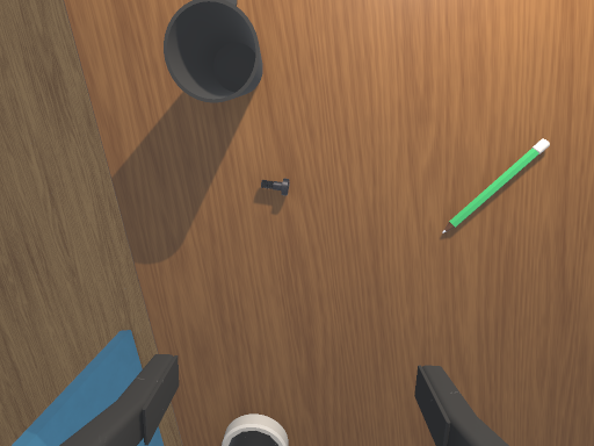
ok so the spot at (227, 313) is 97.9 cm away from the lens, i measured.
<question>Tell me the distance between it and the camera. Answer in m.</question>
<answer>0.979 m.</answer>
